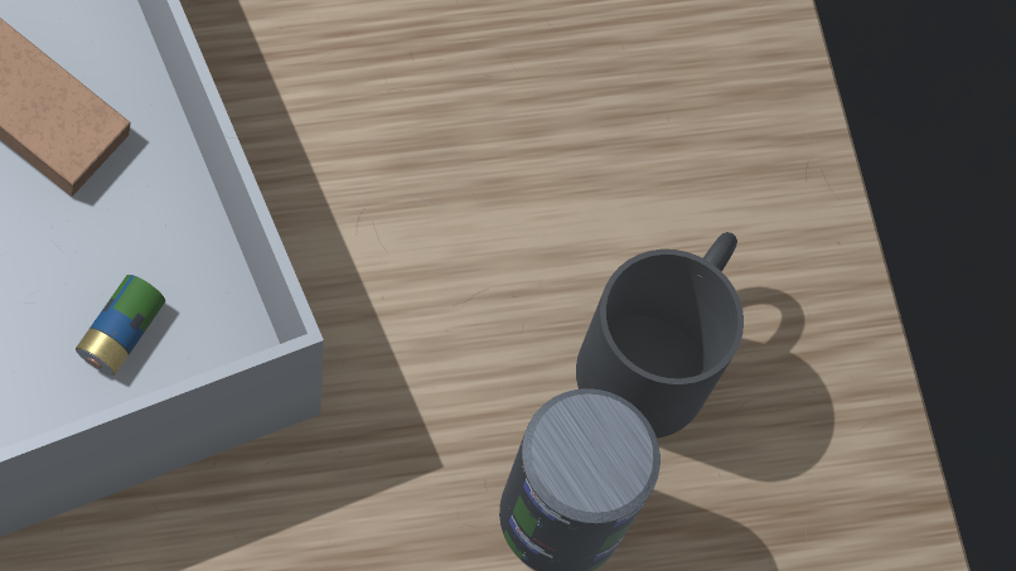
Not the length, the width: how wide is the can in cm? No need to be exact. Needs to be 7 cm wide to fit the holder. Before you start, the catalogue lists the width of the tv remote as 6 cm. about 6 cm
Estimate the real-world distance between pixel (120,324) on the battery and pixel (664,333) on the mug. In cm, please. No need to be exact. about 30 cm
